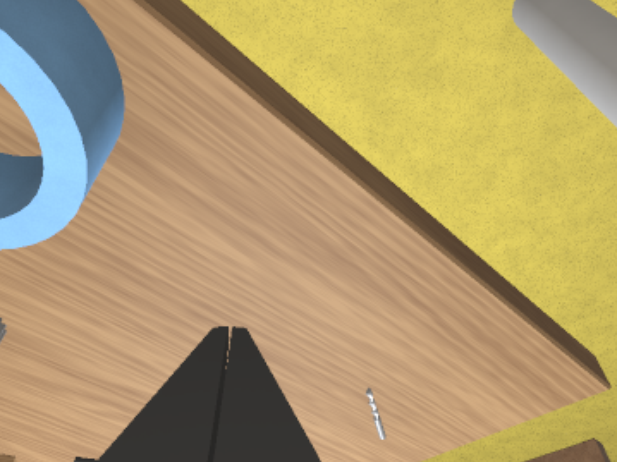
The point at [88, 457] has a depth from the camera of 42.6 cm.
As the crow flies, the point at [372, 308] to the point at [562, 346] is 13.1 cm.
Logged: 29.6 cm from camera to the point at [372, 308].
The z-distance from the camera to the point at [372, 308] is 29.6 cm.
